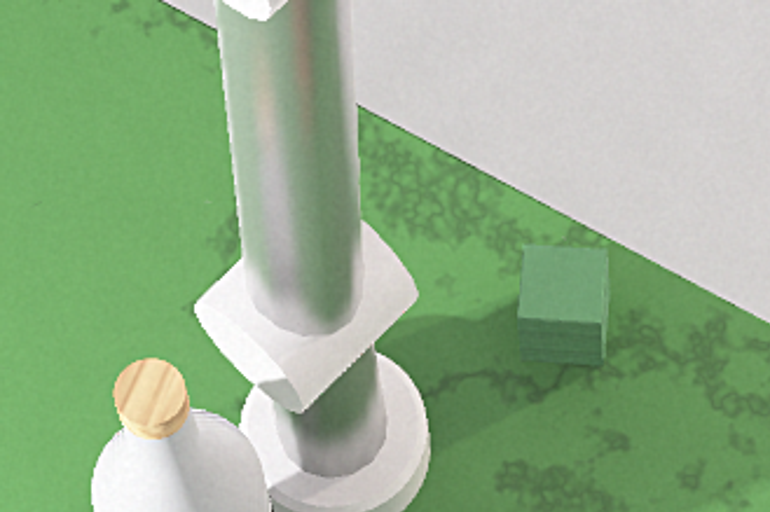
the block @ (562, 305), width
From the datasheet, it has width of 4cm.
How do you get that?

Real size = 4.0 cm (given)
Answer: 4.0 cm
